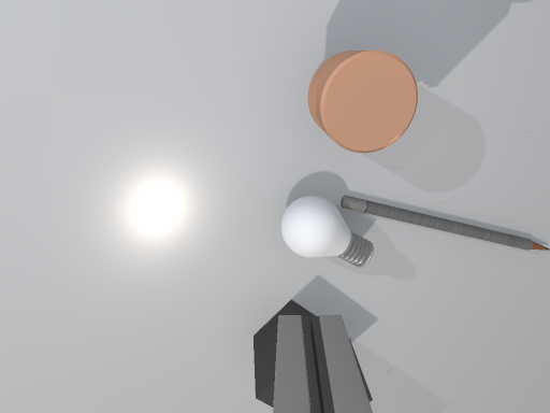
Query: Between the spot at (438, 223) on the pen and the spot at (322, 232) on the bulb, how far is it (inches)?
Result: Approximately 3.2in
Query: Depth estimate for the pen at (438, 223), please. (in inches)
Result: Approximately 8.4in
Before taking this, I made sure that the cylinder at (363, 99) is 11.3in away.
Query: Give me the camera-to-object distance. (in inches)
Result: 11.3in
